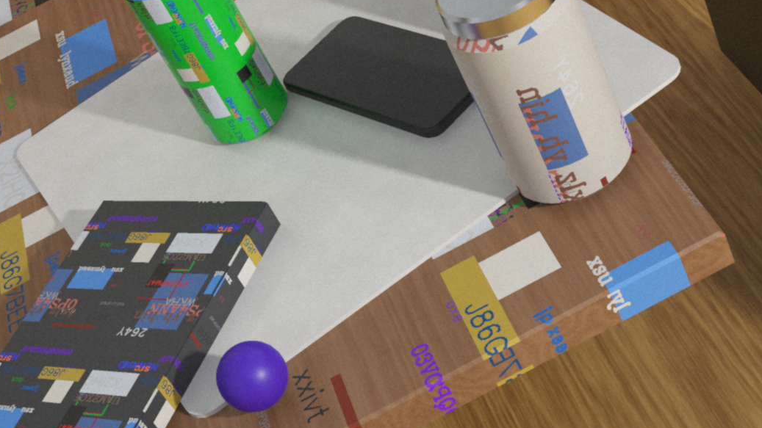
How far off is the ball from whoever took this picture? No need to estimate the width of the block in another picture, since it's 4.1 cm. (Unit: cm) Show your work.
True size ≈ 3.9 cm
Opposite edges: (216, 376), (287, 376)
Size in the image = 287 − 216 = 71 px
Focal length ≈ 1530 px
Depth = focal length × true size / size in the image = 1530 × 3.9 / 71 = 84.0 cm
